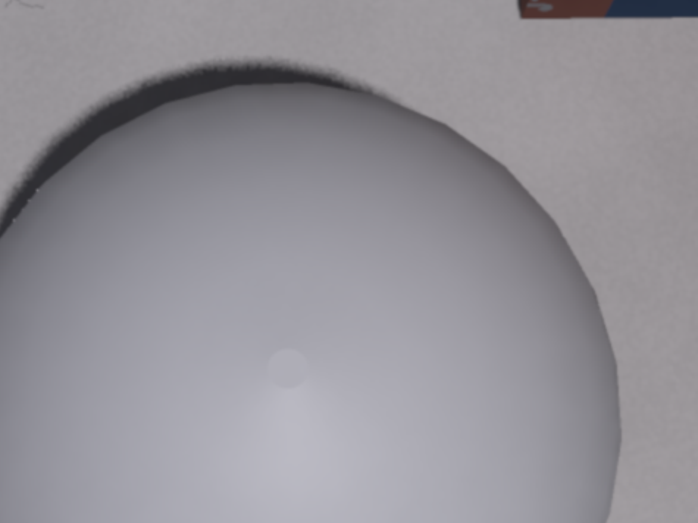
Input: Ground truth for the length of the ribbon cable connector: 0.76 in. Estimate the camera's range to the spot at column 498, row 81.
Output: 10.2 in
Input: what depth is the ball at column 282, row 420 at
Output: 7.2 in
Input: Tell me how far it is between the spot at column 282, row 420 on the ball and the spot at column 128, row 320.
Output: 0.6 in
